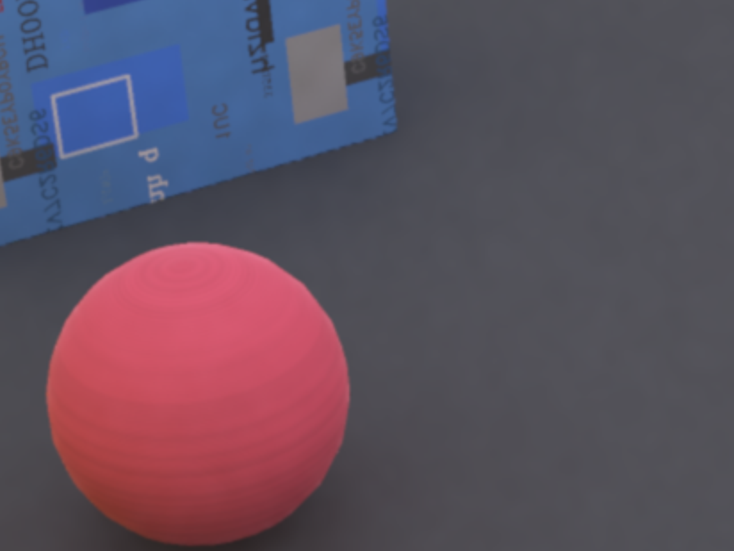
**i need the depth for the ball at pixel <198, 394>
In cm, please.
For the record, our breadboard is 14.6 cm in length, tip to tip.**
65 cm

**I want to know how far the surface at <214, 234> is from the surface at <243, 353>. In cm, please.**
16 cm

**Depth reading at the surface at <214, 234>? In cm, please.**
81 cm

